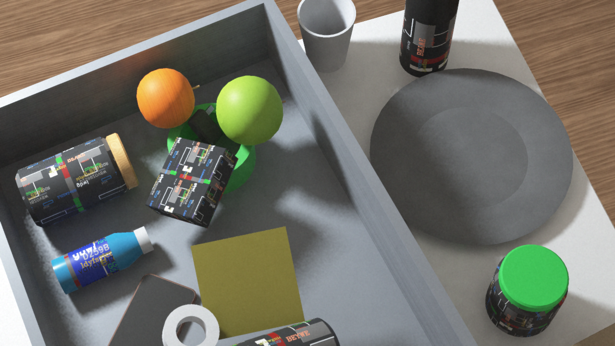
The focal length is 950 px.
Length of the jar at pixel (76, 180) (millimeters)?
128mm
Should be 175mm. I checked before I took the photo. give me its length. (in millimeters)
175mm
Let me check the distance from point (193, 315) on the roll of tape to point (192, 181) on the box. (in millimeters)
226mm
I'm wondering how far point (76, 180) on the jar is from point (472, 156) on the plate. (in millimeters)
655mm
